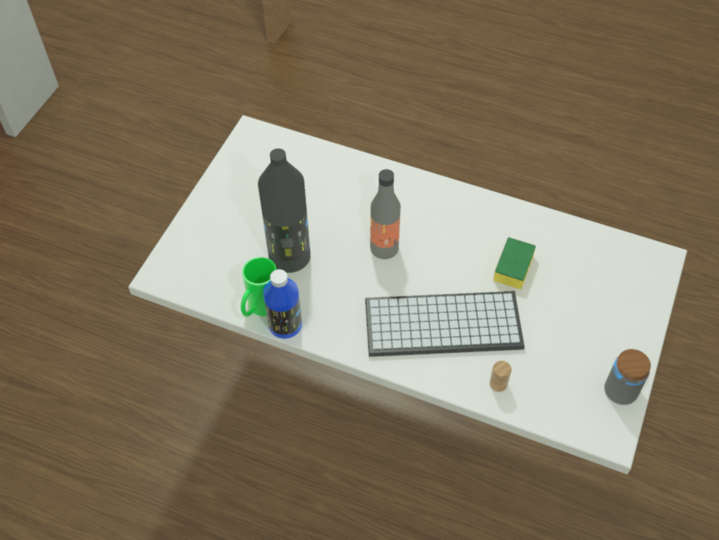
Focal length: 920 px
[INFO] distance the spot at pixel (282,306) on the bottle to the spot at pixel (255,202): 1.2 ft
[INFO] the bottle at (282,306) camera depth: 5.6 ft
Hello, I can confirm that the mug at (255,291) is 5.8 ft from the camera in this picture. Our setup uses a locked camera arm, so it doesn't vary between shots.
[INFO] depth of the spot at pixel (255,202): 6.6 ft
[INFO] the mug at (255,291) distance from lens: 5.8 ft
